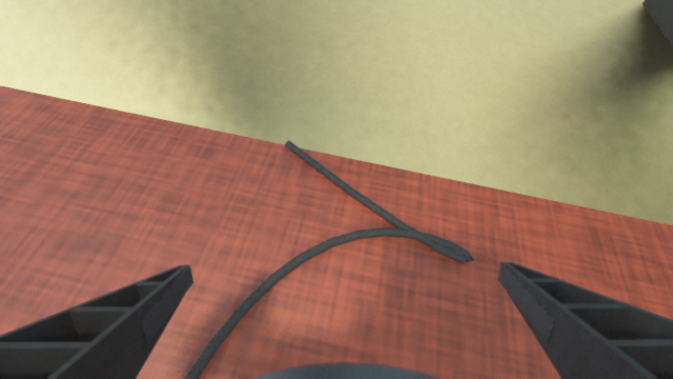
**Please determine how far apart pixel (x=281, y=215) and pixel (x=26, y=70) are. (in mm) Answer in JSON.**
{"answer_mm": 1852}

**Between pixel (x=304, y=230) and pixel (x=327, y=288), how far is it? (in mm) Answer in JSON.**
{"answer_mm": 38}

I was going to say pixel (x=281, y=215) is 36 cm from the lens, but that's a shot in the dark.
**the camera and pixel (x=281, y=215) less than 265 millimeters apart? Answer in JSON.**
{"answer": true}

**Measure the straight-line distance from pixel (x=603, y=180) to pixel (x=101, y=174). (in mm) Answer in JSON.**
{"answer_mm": 1624}

